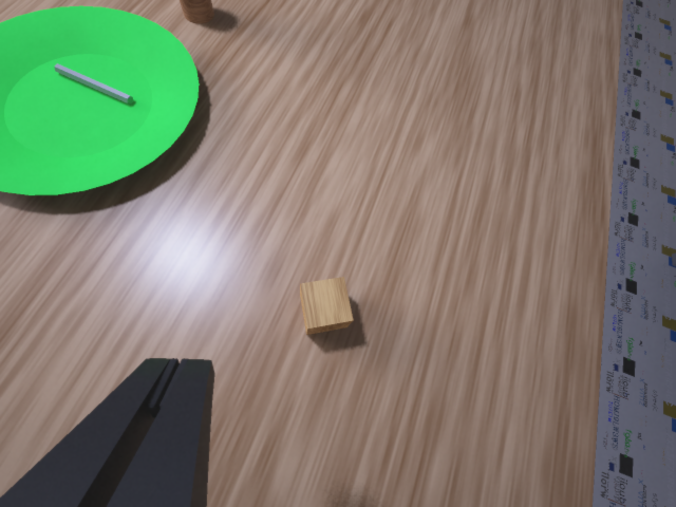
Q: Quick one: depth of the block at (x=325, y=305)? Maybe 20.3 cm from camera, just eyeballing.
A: 22.1 cm
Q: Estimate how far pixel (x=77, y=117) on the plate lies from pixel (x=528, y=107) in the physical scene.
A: 43.2 cm
